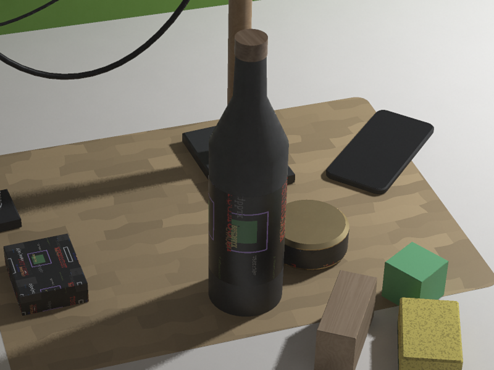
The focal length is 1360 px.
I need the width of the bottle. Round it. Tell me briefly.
About 7 cm across.

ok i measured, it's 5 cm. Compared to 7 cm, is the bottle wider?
No

